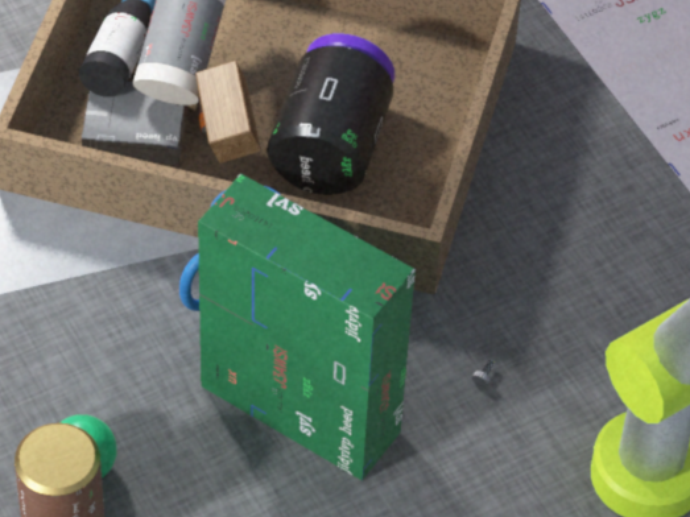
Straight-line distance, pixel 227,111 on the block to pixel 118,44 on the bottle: 0.13 m.
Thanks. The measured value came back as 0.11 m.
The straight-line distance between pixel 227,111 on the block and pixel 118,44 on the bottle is 0.11 m.
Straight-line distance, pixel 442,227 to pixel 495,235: 0.09 m.
